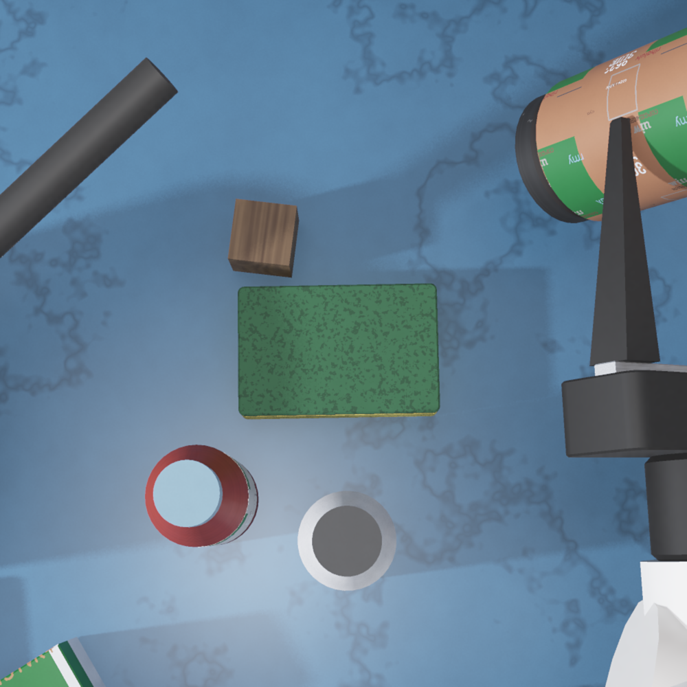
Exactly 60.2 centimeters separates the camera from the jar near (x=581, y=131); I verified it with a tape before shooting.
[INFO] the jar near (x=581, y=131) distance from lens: 60.2 centimeters
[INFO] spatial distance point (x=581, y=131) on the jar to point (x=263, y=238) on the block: 17.9 centimeters
